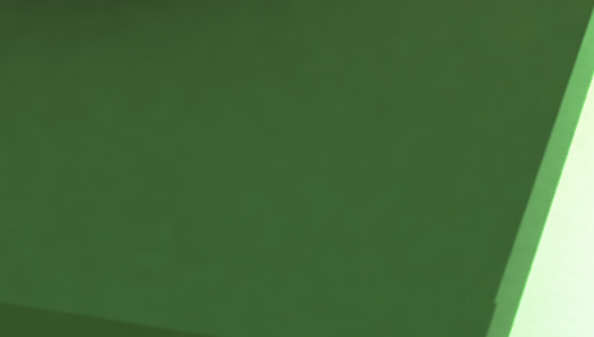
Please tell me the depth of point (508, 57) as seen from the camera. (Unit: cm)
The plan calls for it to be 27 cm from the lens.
31.7

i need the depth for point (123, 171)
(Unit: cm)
29.3

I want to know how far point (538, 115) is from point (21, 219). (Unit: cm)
7.1

